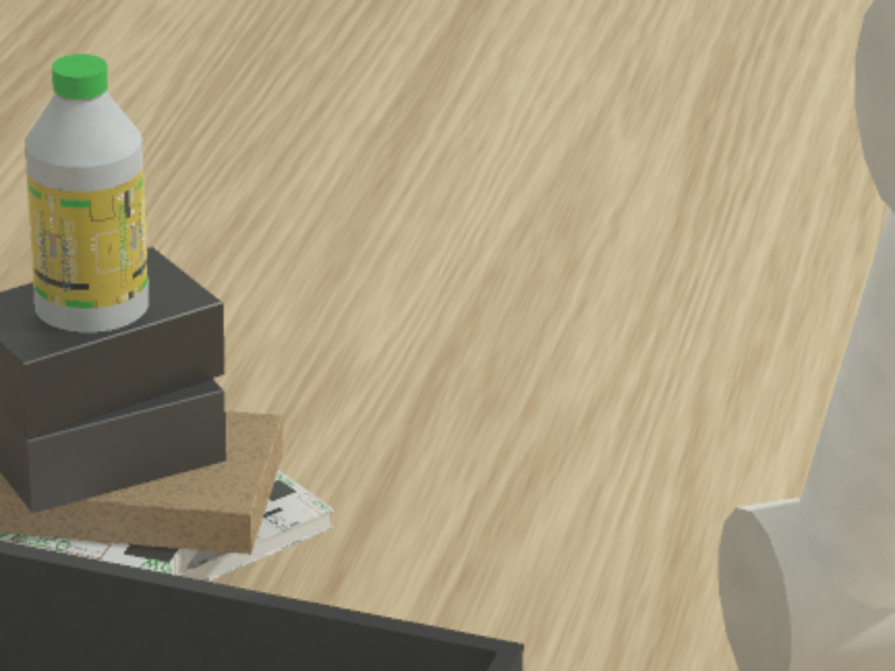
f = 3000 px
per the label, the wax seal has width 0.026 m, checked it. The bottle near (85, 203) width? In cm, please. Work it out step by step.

Depth ≈ 162.8 cm
Opposite edges: (27, 195), (143, 190)
Size in pixels = √((143 − 27)² + (195 − 190)²) = 116 px
Real size = depth × size in pixels ÷ focal length = 162.8 × 116 ÷ 3000 = 6.3 cm
